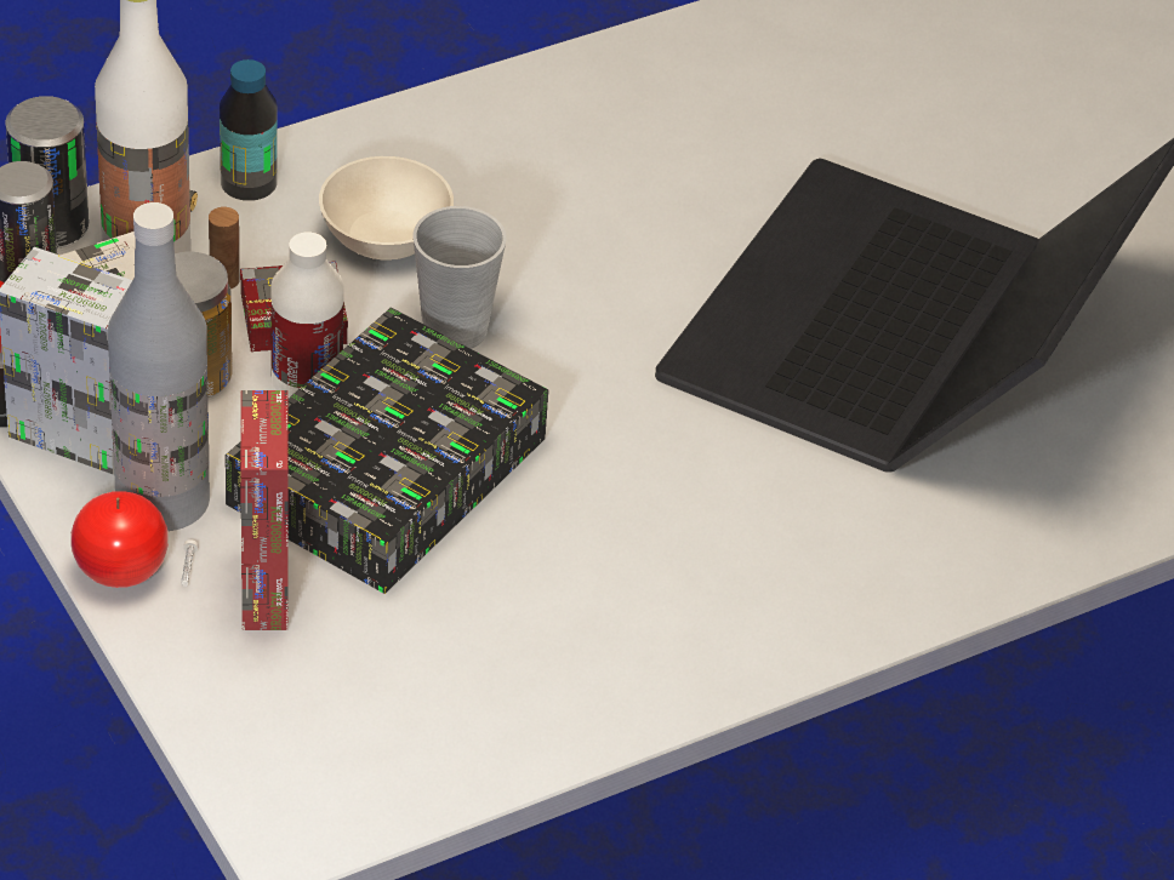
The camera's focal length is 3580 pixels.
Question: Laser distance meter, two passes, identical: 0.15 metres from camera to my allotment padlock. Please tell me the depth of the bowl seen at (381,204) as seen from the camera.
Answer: 3.13 metres

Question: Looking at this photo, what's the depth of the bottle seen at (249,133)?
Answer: 3.09 metres

